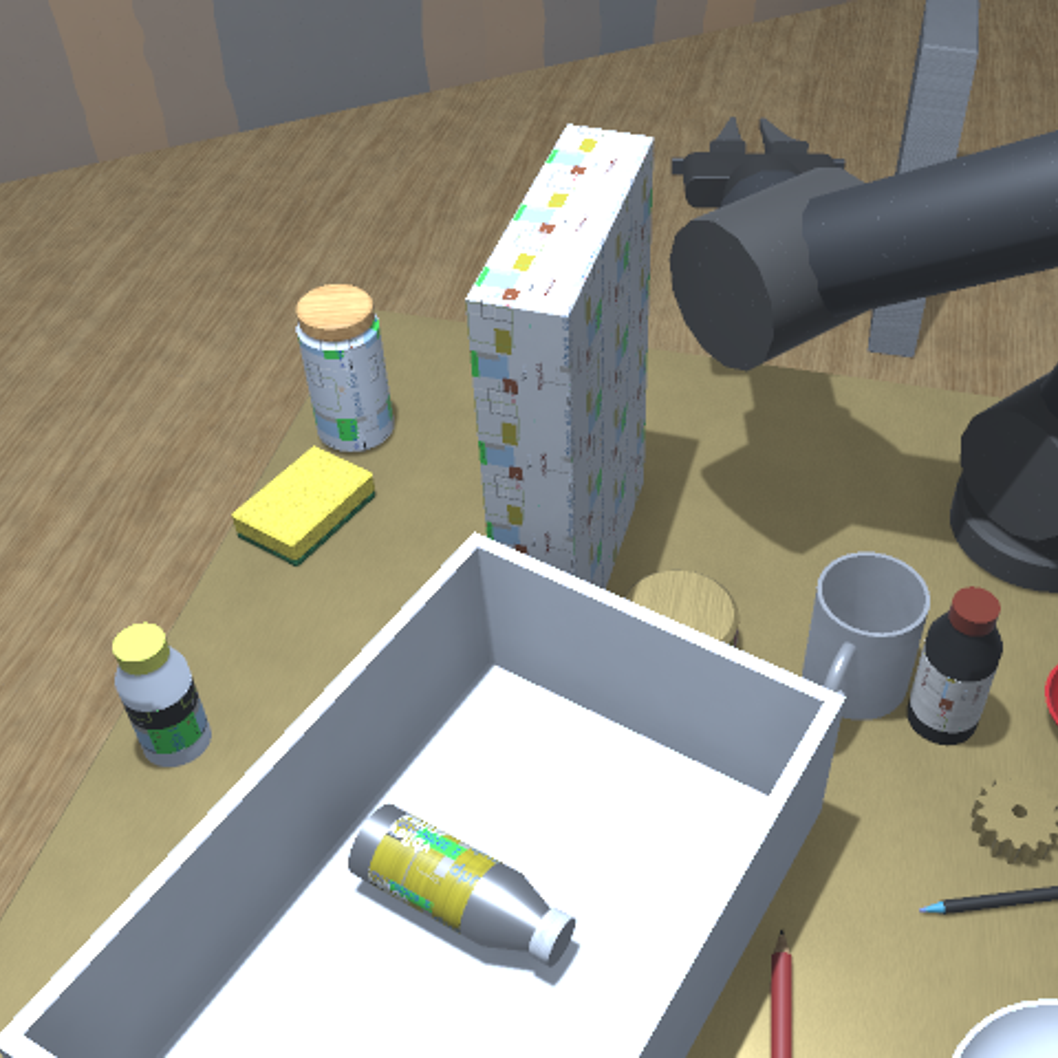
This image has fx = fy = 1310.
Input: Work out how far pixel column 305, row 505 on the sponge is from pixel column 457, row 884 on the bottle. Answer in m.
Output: 0.359 metres
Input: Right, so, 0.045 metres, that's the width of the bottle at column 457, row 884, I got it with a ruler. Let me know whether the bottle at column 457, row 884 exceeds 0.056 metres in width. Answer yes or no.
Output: No
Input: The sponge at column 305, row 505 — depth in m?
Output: 0.985 metres
